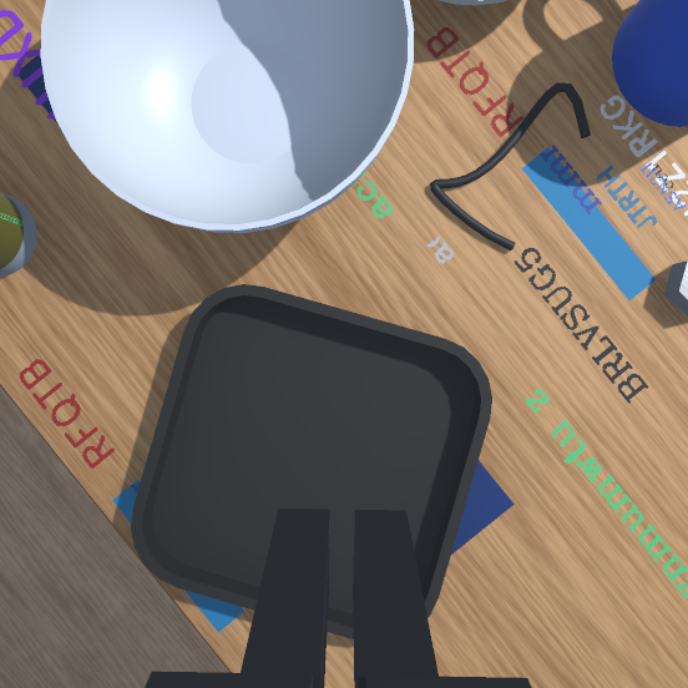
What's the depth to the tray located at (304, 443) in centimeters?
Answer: 36
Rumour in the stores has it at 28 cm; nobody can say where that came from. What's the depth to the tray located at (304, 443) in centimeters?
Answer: 36
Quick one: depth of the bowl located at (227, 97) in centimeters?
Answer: 36
